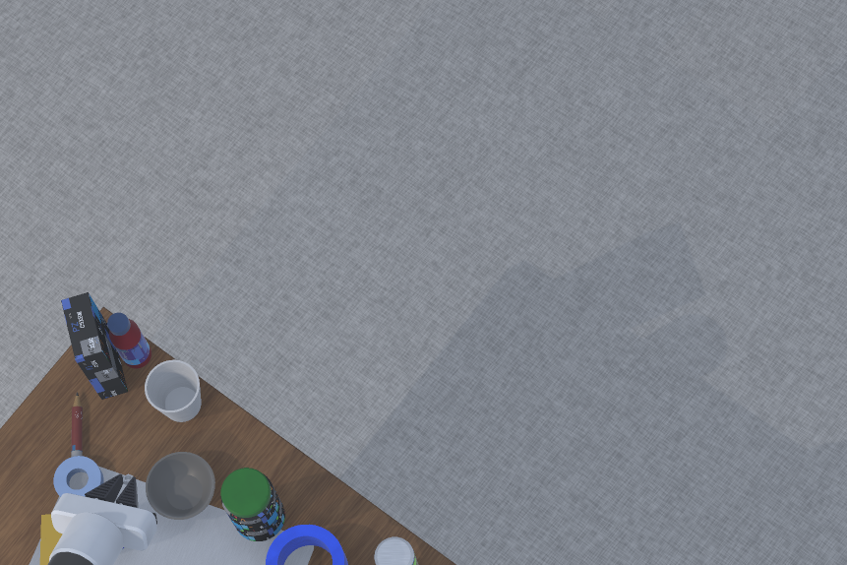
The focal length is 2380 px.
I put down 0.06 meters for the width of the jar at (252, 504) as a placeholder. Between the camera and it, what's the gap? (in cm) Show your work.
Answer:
Actual span ≈ 7.2 cm
Edge pixels: (228, 516), (275, 492)
Span in the image = √((275 - 228)² + (516 - 492)²) = 53 px
Depth = focal length · actual span / span in the image = 2380 · 7.2 / 53 = 323.3 cm
